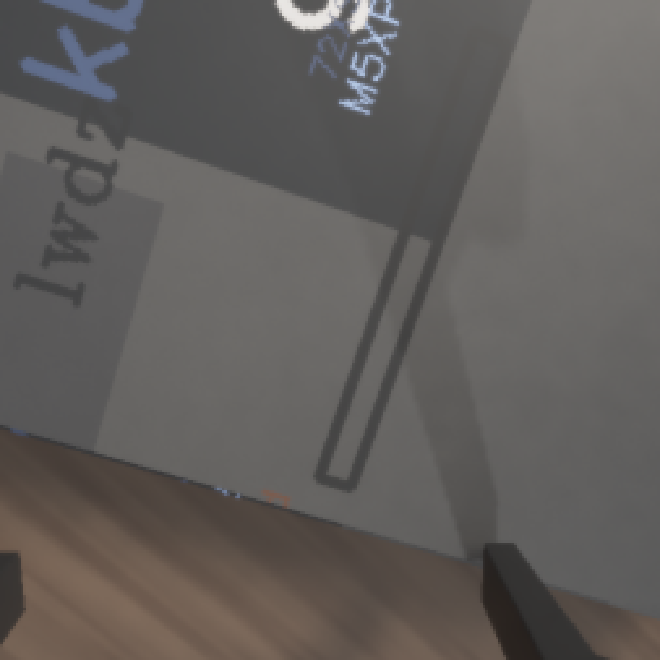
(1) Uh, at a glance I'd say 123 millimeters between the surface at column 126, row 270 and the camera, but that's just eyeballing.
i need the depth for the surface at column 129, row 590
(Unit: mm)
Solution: about 156 millimeters
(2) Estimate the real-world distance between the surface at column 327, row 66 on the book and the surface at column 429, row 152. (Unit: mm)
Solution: about 19 millimeters
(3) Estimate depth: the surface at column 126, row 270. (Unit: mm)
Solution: about 117 millimeters
